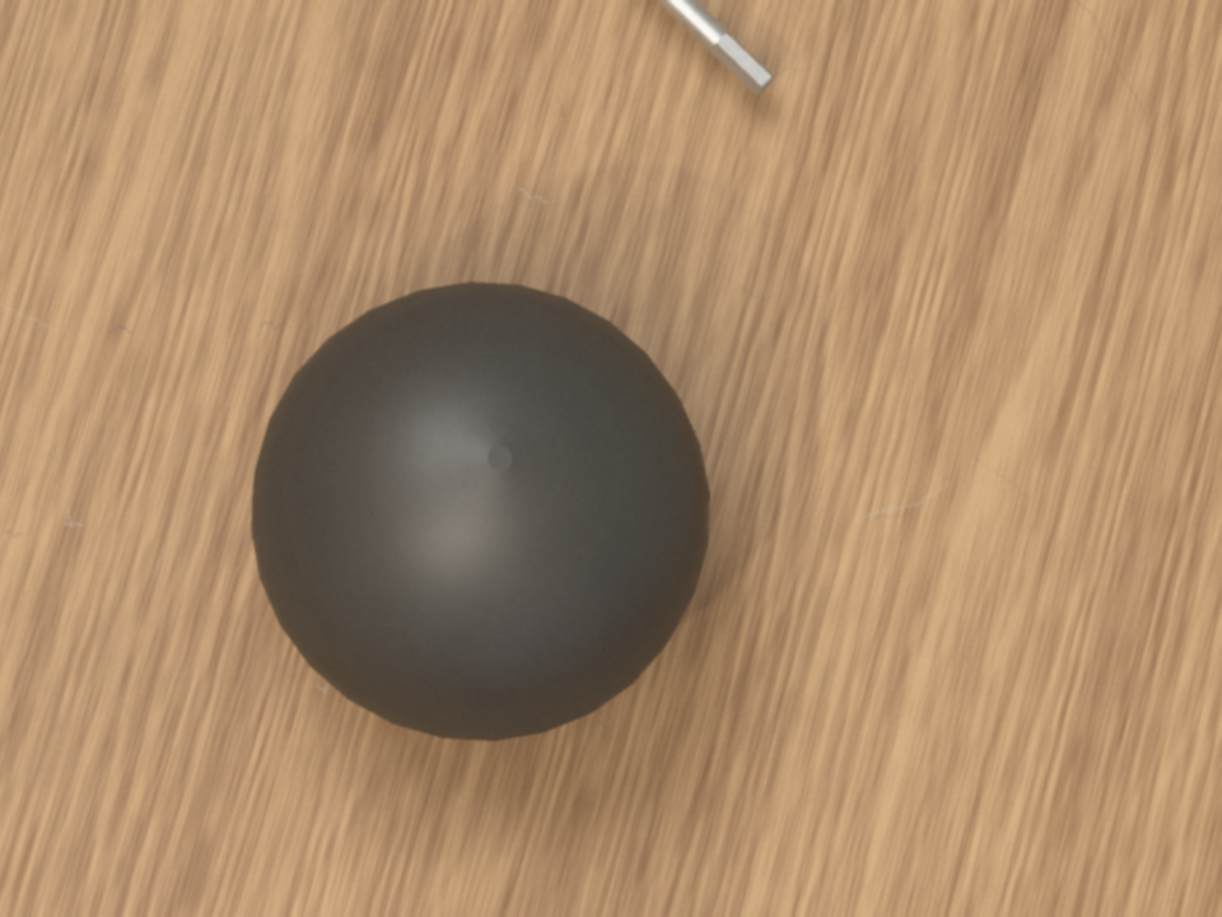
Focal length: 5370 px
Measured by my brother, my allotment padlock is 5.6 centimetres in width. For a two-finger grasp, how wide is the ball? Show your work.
Distance from the camera ≈ 76.8 cm
Edges: (261, 449), (699, 572)
Size in the image = √((699 - 261)² + (572 - 449)²) = 455 px
Physical size = distance from the camera × size in the image / focal length = 76.8 × 455 / 5370 = 6.5 cm
